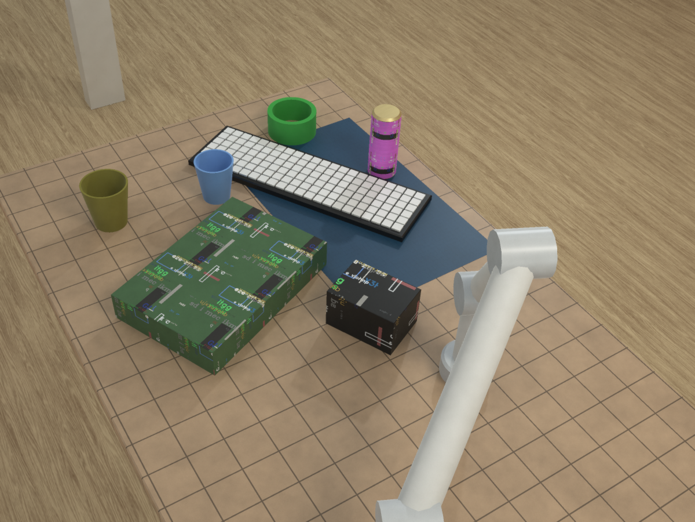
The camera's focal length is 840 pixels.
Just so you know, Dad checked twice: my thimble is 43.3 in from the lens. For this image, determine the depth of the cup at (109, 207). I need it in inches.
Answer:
Approximately 53.9 in
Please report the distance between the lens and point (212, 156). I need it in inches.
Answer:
Approximately 57.9 in
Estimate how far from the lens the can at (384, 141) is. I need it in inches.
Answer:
Approximately 58.5 in
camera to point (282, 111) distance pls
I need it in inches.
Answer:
Approximately 65.2 in
